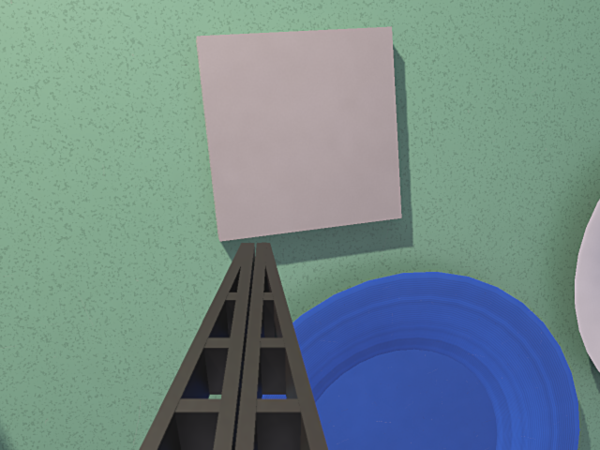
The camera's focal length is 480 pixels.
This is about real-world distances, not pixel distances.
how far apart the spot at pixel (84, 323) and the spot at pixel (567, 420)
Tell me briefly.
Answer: I'd say 27.6 centimetres.
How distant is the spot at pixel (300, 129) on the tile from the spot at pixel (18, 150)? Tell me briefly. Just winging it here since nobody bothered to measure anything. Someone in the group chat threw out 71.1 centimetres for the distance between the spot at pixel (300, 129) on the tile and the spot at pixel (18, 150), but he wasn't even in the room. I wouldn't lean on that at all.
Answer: Close to 12.9 centimetres.
